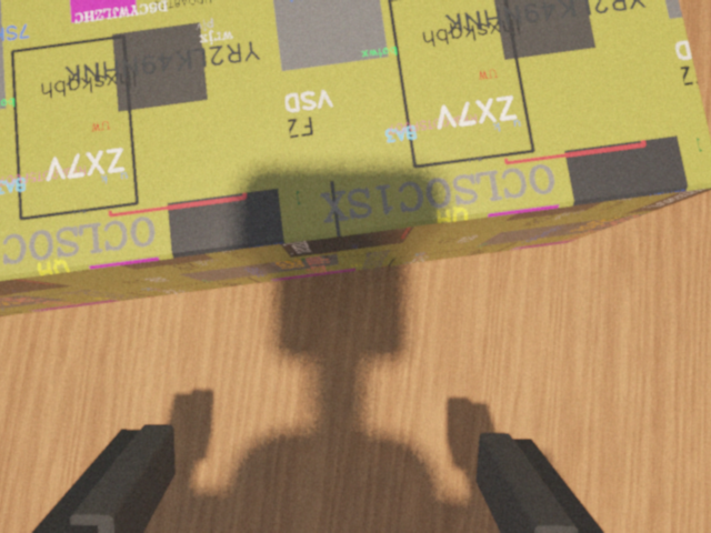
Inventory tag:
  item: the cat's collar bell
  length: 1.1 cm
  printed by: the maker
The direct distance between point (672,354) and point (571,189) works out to 9.6 cm.
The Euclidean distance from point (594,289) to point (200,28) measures 13.6 cm.
